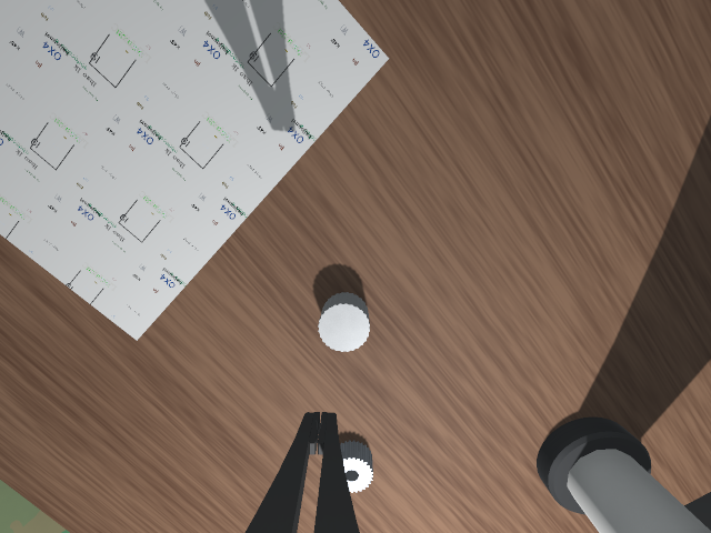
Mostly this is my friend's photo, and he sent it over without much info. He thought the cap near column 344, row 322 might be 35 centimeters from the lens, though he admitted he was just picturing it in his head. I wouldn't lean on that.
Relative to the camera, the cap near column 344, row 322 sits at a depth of 21 centimeters.
